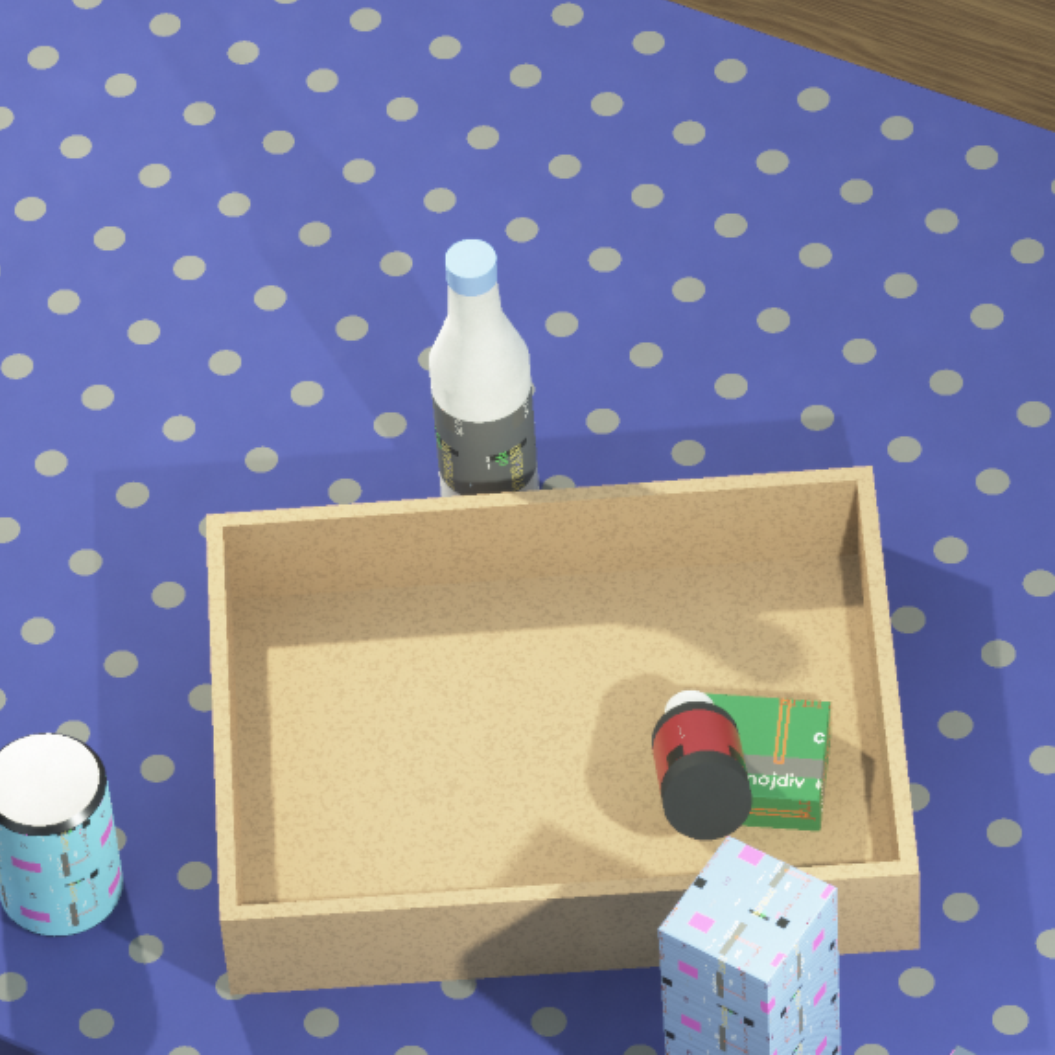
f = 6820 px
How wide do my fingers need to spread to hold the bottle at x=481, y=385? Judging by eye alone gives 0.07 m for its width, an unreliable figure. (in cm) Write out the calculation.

Distance from the camera ≈ 407.4 cm
Edge pixels: (429, 371), (529, 362)
Apparent size = sqrt((529 - 429)^2 + (371 - 362)^2) = 100 px
Real size = distance from the camera * apparent size / focal length = 407.4 * 100 / 6820 = 6.0 cm
